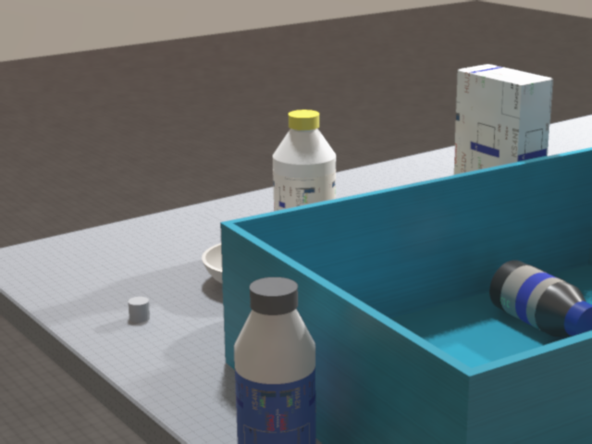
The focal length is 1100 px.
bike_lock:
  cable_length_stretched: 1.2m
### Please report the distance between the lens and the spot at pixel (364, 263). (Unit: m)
0.926m

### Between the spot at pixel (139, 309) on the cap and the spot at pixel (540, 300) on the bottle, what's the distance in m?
0.342m

